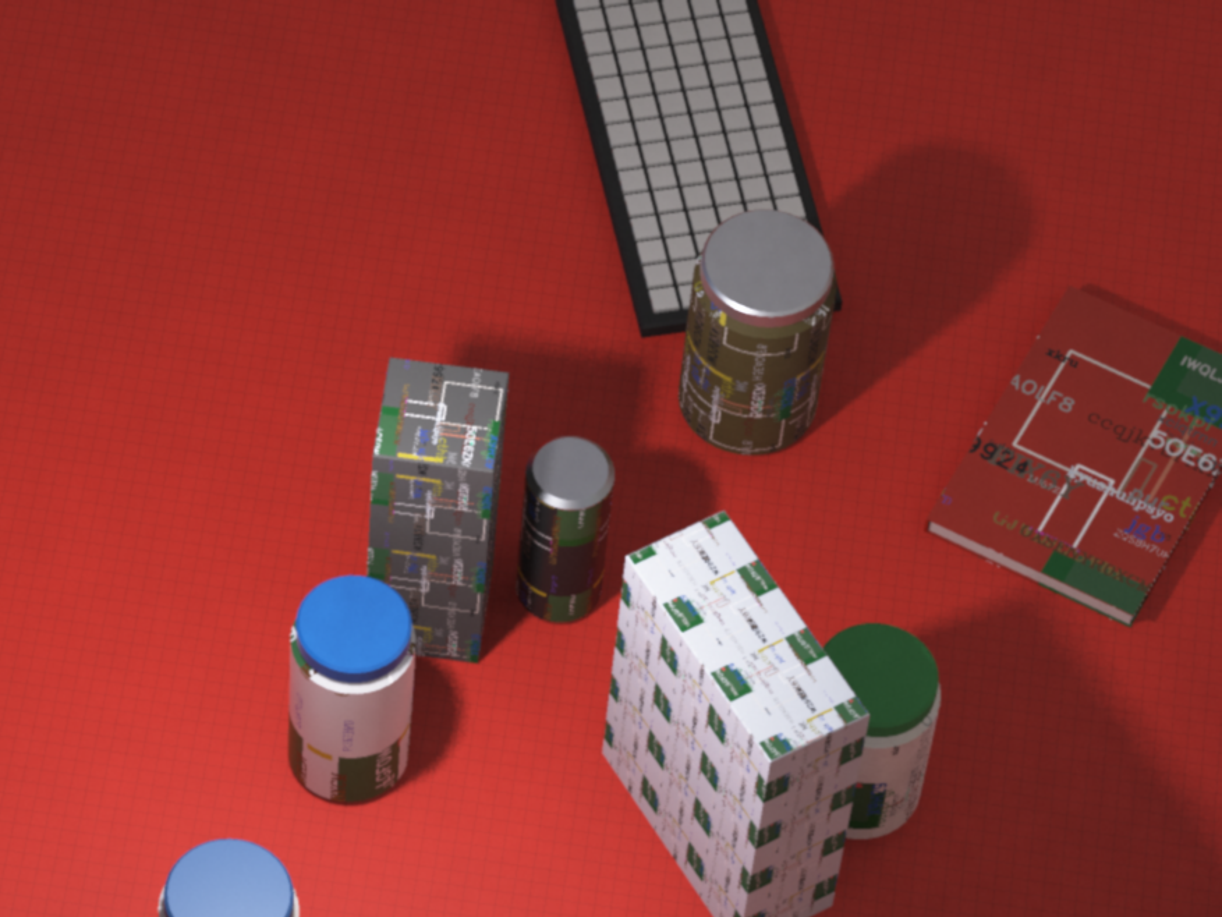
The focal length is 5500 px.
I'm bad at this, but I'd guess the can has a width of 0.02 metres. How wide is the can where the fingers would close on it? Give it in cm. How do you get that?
Depth ~ 329.2 cm
Edges: (521, 525), (606, 533)
Size in pixels = sqrt((606 - 521)**2 + (533 - 525)**2) = 85 px
Real size = depth * size in pixels / focal length = 329.2 * 85 / 5500 = 5.1 cm
